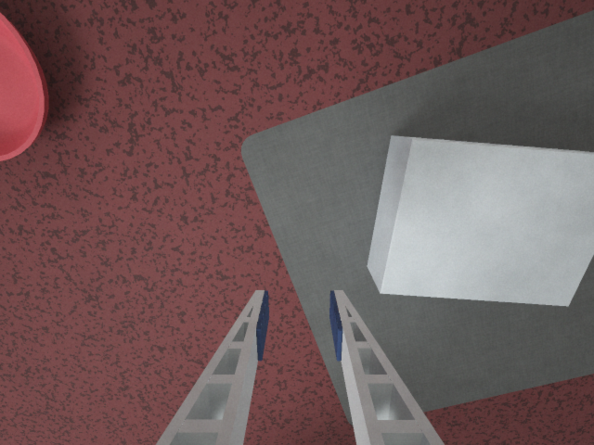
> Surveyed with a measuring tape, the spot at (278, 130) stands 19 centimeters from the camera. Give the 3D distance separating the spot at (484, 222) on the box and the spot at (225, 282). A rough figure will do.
Approx. 19 centimeters
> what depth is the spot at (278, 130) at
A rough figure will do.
19 centimeters
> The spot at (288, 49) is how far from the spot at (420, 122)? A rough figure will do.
Approx. 10 centimeters
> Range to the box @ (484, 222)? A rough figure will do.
Approx. 17 centimeters
